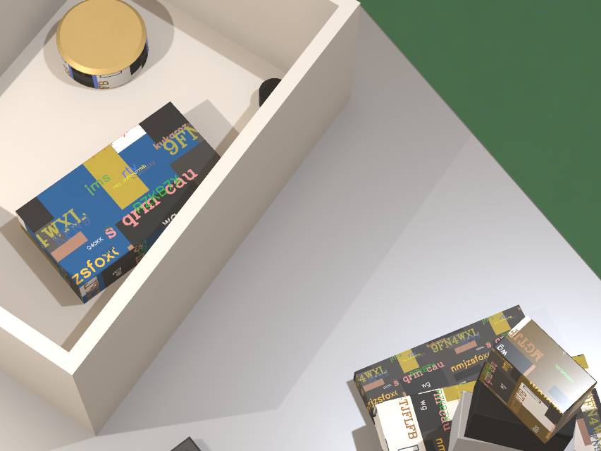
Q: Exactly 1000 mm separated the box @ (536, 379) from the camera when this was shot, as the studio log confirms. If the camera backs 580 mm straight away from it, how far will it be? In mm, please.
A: 1580
